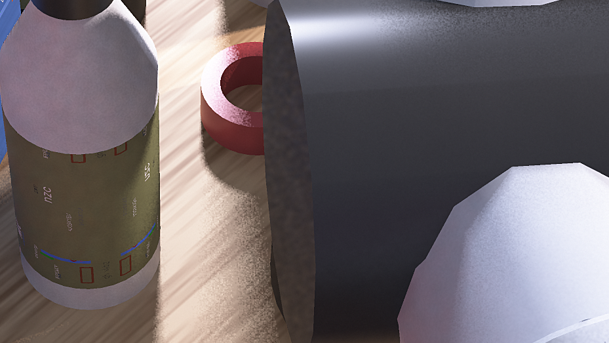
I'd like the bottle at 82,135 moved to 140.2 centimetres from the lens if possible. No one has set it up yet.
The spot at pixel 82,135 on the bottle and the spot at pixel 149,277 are 11.1 centimetres apart.
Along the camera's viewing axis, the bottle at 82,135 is 59.6 centimetres out.
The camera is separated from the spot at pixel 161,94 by 75.4 centimetres.
